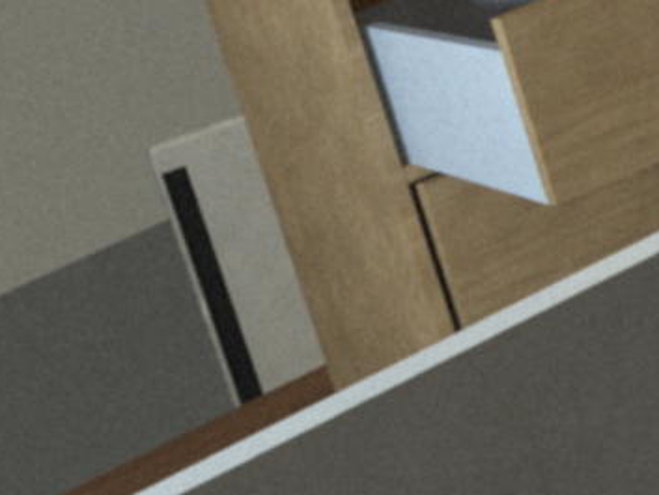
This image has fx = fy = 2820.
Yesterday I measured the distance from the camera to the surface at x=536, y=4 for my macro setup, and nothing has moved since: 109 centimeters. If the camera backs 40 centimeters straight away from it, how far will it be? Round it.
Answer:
149 centimeters
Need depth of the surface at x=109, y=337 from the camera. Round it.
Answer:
441 centimeters
